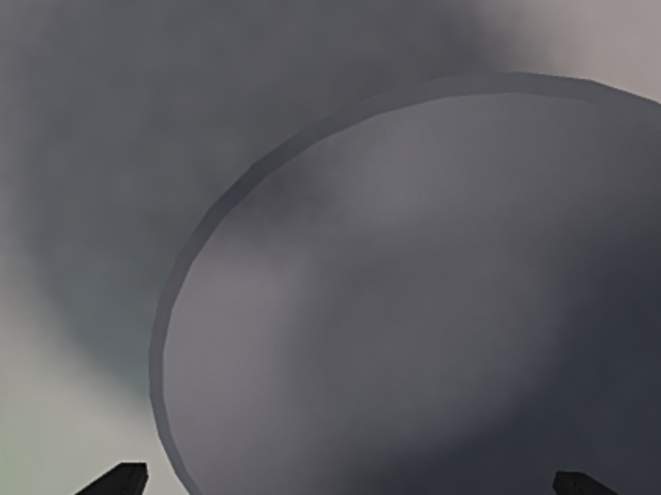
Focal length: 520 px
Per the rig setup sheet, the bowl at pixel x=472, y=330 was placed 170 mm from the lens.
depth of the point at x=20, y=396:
181 mm
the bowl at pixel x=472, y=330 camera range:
170 mm
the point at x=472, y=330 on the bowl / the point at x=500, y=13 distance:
90 mm
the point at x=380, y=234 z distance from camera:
158 mm
